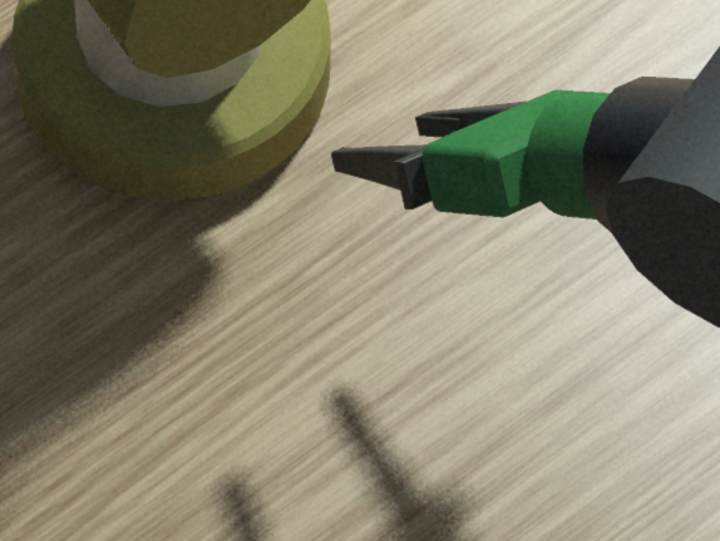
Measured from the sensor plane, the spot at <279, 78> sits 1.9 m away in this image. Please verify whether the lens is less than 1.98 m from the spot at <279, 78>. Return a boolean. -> true
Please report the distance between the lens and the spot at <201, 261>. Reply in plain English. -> 1.89 m.
